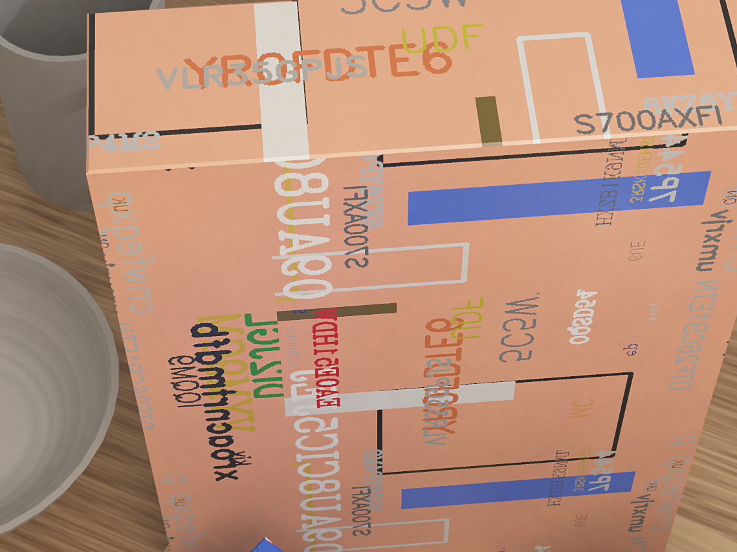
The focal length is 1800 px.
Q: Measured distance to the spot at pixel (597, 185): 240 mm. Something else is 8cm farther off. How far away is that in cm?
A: 32cm
